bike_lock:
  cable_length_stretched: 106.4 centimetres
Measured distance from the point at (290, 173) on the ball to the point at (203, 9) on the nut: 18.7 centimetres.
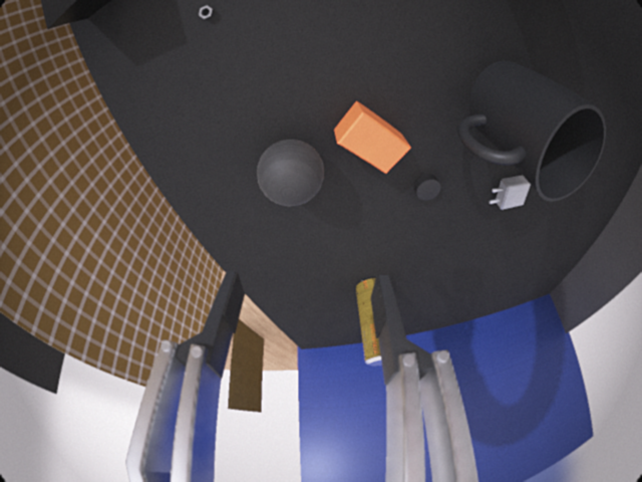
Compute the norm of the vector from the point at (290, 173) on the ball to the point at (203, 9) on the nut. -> The point at (290, 173) on the ball and the point at (203, 9) on the nut are 18.7 centimetres apart.
